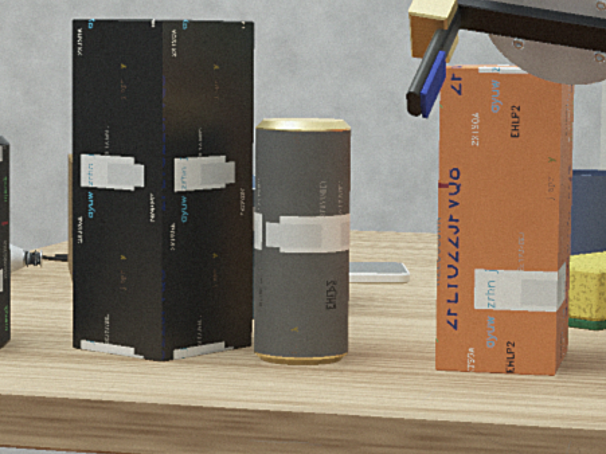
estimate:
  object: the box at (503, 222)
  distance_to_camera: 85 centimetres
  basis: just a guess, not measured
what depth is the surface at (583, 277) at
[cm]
120.5
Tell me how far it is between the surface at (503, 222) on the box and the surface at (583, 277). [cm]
18.5
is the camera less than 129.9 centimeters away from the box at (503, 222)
Yep
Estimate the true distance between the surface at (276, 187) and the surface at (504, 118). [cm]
12.9
